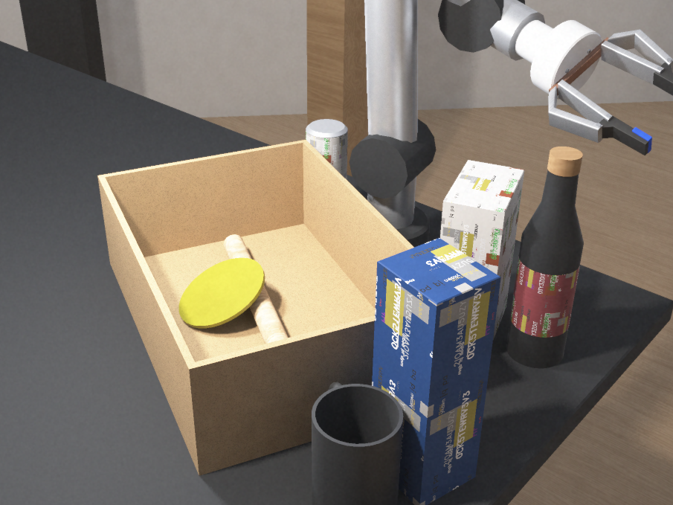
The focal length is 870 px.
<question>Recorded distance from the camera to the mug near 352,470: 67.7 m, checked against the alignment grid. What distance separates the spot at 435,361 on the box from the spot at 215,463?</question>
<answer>That's roughly 23.8 cm.</answer>
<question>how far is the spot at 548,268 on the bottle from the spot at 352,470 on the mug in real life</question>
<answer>Straight line: 29.5 cm.</answer>
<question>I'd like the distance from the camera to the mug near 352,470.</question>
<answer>It looks closer to 67.7 cm, so I'd double-check that 67.7 m.</answer>
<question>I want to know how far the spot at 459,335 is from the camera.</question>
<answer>Roughly 66.4 cm from the viewpoint.</answer>
